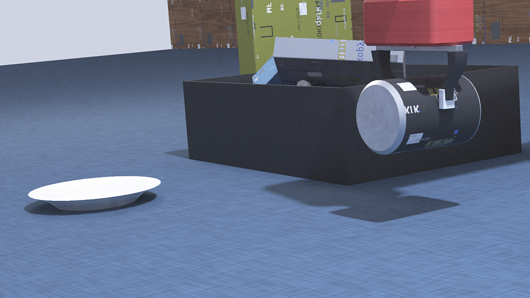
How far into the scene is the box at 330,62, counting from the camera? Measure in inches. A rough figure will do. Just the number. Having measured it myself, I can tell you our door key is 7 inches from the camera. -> 58
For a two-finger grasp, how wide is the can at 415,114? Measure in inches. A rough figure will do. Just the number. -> 3
